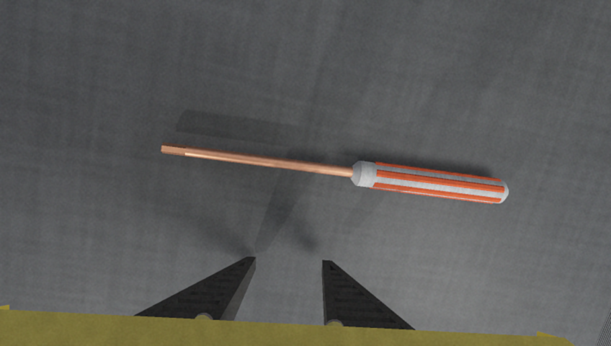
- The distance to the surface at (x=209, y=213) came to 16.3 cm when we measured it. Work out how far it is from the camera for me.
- 16.3 cm.
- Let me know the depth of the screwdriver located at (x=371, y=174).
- 15.6 cm.
